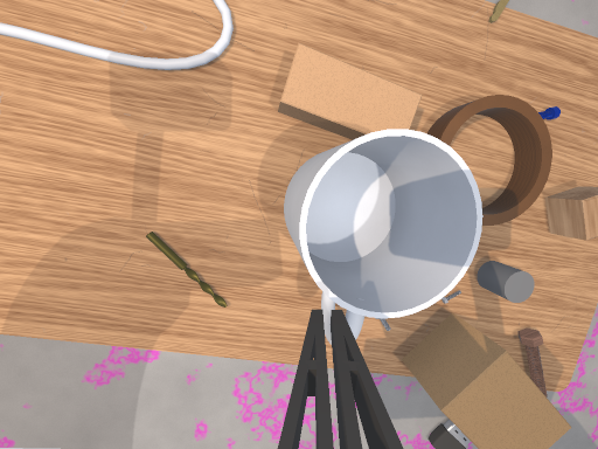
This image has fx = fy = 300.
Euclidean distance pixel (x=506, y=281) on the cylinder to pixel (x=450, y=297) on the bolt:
43 mm
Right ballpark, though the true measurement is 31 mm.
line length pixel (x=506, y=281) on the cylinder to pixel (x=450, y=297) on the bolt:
31 mm
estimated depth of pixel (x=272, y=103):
151 mm
